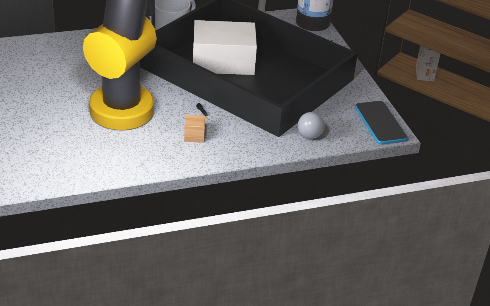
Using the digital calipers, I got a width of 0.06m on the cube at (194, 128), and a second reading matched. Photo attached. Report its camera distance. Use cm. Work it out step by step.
Actual size: about 6.0 cm (as stated)
Edges: (184, 128), (204, 129)
Apparent size = sqrt((204 - 184)^2 + (129 - 128)^2) = 20 px
Focal length: about 890 px
Depth = focal length * actual size / apparent size = 890 * 6.0 / 20 = 267.0 cm
